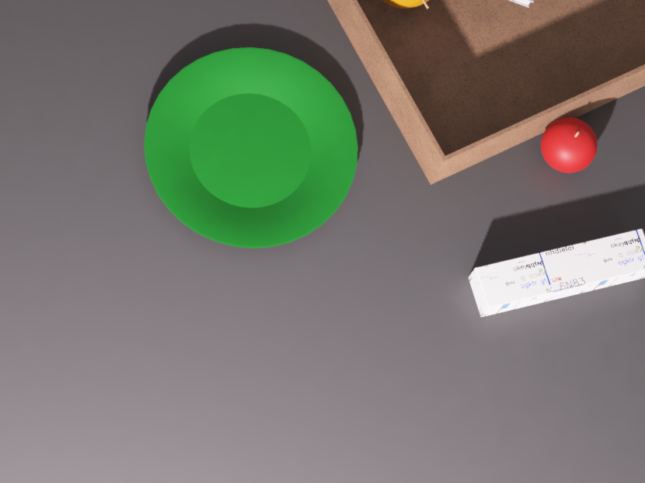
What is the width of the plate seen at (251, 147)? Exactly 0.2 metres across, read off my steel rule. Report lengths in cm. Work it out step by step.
True size = 20.0 cm, as given
No estimate is needed, so the answer is 20.0 cm.
